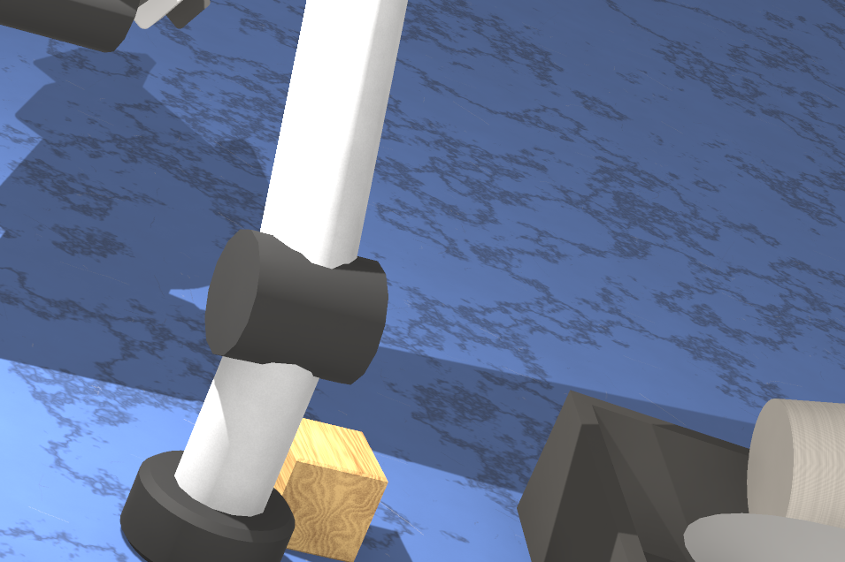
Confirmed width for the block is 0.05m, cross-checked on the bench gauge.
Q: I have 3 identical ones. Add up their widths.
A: 0.15m.
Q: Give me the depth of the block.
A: Approximately 1.43m.
